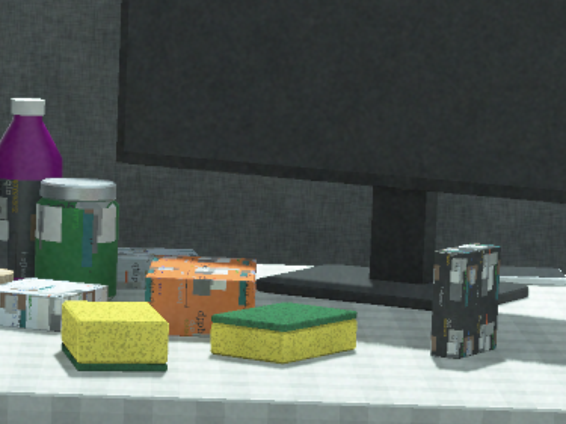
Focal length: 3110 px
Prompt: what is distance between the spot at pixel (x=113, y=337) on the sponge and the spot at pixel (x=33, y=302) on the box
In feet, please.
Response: 0.7ft

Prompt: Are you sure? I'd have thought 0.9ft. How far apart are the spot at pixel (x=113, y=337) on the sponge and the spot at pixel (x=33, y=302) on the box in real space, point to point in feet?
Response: 0.7ft

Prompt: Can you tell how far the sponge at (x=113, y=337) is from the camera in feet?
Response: 7.8ft

